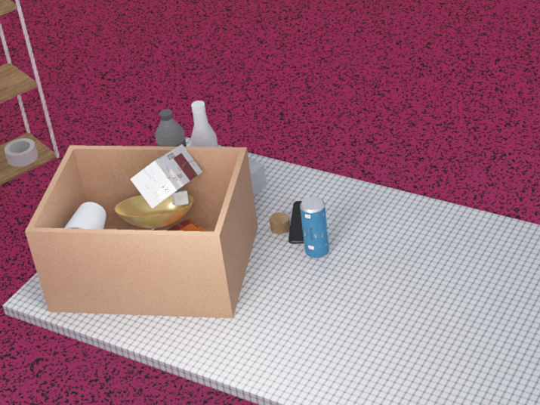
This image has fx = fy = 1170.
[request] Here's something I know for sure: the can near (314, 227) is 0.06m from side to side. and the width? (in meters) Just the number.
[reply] 0.06
